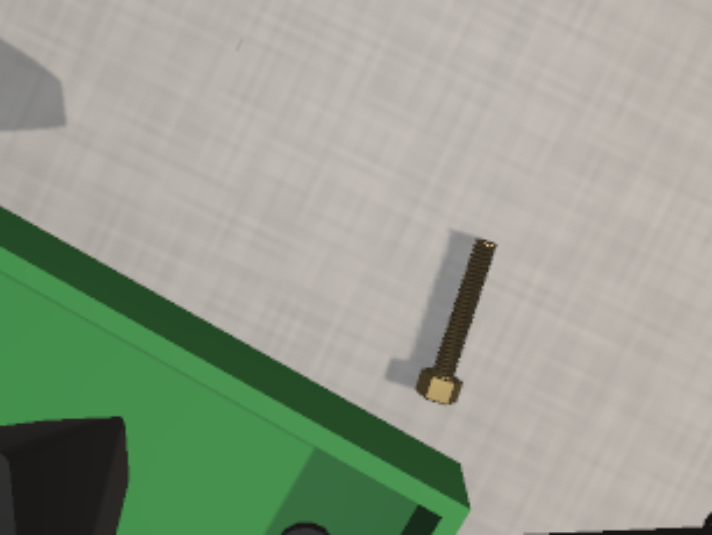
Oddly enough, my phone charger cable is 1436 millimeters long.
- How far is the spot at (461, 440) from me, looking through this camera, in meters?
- The camera sees the spot at (461, 440) at a depth of 0.268 m.
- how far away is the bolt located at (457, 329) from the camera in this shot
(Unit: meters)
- Measured from the camera, the bolt located at (457, 329) is 0.257 m away.
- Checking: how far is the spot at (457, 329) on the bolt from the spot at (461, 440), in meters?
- In the real scene, the spot at (457, 329) on the bolt and the spot at (461, 440) are separated by 0.026 m, point to point.
